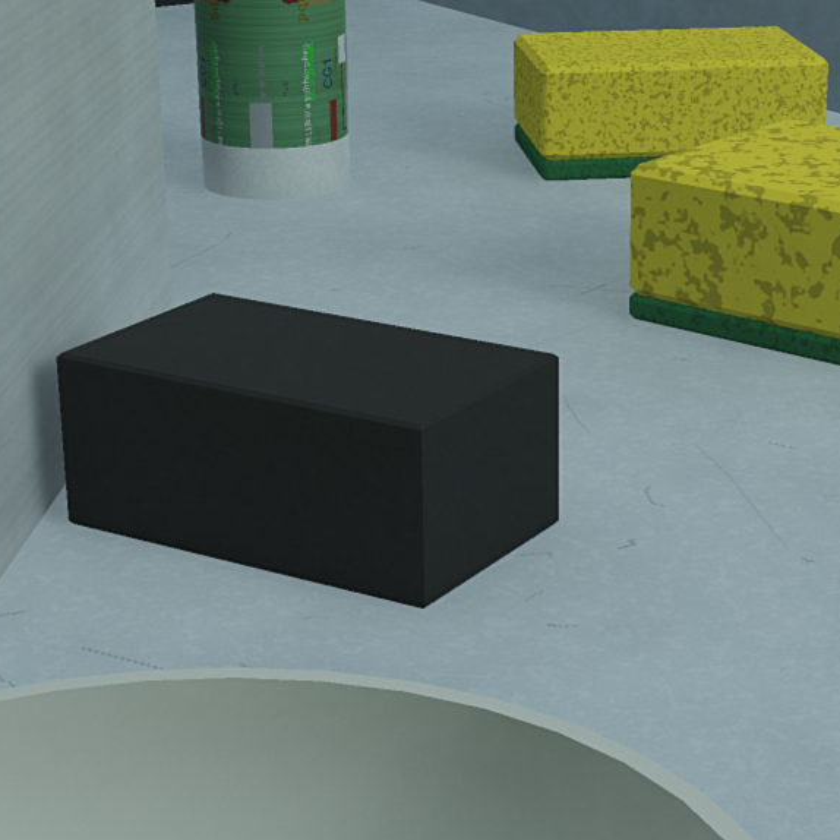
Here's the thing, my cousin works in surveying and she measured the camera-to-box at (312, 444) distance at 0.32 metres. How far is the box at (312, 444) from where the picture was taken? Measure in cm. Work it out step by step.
Depth = 32.0 cm, as given
There's nothing to calculate: the depth is 32.0 cm.
